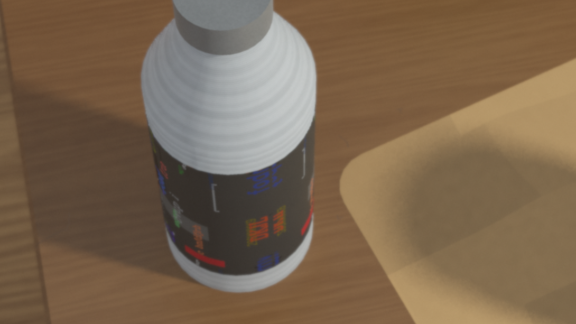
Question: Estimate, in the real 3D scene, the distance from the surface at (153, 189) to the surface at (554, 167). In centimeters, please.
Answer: approximately 15.9 cm

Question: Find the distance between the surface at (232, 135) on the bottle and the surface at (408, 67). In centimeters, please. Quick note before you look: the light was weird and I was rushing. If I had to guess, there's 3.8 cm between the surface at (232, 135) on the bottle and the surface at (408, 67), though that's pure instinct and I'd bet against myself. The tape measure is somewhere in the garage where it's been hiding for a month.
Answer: approximately 16.4 cm

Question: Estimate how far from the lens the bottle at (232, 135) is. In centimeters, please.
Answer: approximately 45.7 cm

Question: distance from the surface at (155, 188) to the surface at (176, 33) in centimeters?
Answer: approximately 13.7 cm

